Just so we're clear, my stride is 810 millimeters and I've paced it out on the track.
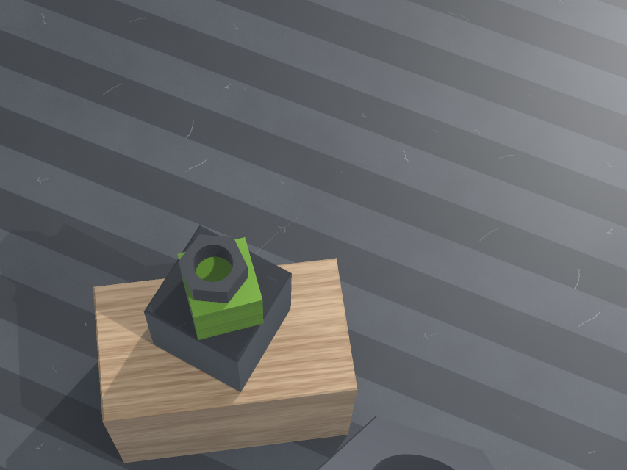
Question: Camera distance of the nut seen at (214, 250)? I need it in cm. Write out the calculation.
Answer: Real span ≈ 2.0 cm
Opposite edges: (186, 281), (242, 255)
Span in the image = √((242 - 186)² + (281 - 255)²) = 62 px
Focal length ≈ 1190 px
Distance = focal length · real span / span in the image = 1190 · 2.0 / 62 = 38.4 cm
